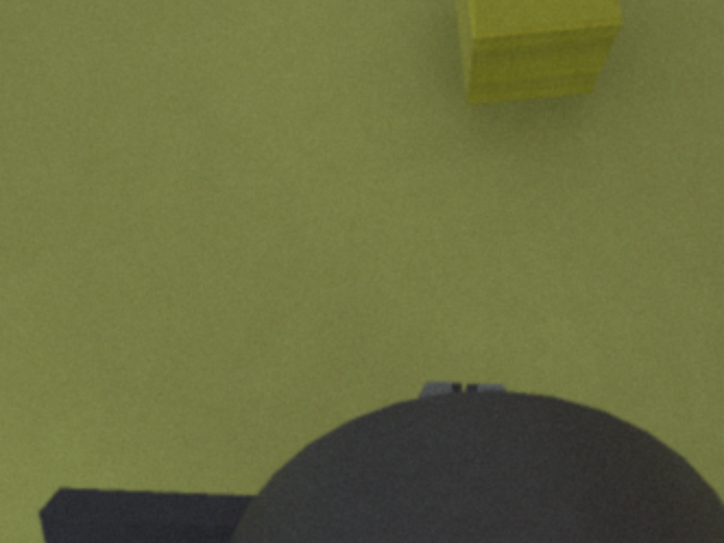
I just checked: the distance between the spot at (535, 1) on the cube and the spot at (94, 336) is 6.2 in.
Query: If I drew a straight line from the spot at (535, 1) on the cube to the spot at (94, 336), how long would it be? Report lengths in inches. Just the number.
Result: 6.2
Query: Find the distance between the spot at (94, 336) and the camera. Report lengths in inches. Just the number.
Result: 8.1
